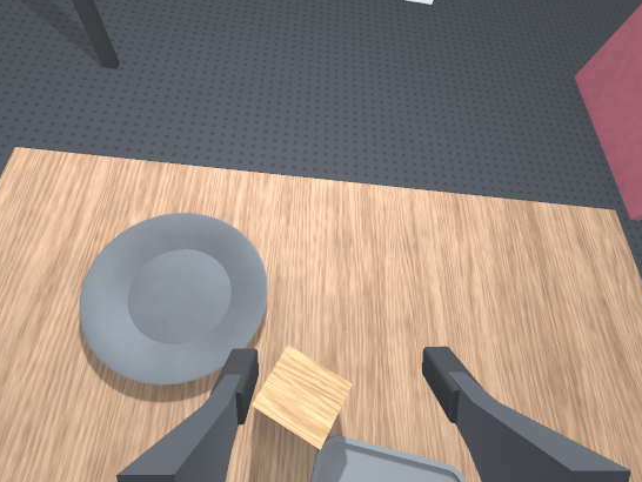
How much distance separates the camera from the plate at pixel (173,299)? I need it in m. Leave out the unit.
0.415
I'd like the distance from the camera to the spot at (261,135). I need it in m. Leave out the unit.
1.347
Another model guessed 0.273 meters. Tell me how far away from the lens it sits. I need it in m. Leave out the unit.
1.347
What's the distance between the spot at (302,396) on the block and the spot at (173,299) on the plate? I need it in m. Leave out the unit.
0.205
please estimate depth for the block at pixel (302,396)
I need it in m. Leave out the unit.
0.313
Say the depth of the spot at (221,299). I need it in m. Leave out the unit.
0.423
